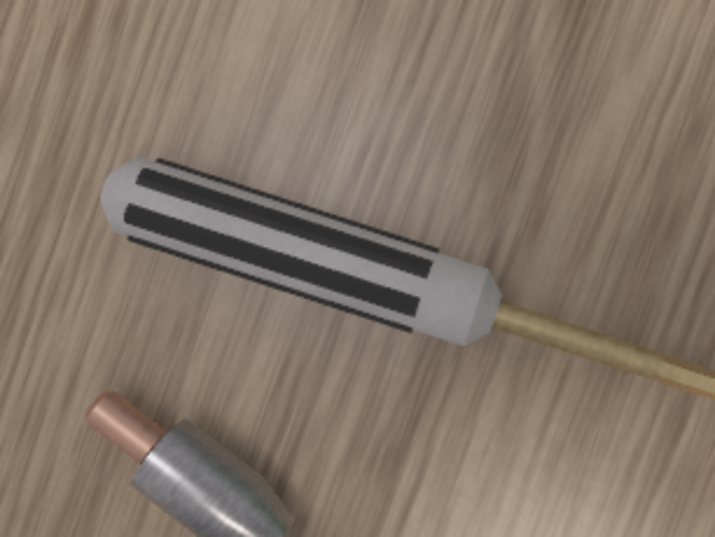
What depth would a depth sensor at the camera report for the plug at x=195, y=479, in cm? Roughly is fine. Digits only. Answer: 13
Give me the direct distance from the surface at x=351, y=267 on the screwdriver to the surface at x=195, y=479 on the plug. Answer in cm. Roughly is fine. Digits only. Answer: 4
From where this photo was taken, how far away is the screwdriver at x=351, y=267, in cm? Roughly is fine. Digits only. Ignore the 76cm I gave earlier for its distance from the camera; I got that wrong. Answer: 13
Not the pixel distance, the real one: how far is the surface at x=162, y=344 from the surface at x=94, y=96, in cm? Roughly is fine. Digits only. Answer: 4
